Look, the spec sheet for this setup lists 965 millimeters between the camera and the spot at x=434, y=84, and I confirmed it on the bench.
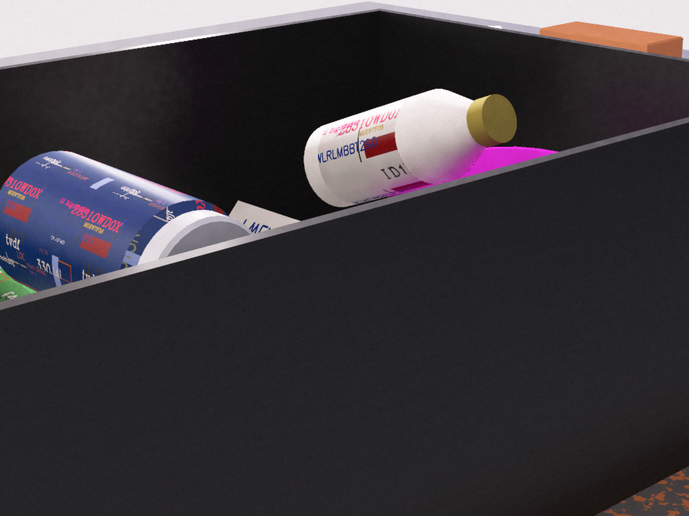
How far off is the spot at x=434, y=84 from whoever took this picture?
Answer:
965 millimeters
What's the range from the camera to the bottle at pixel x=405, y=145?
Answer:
762 millimeters
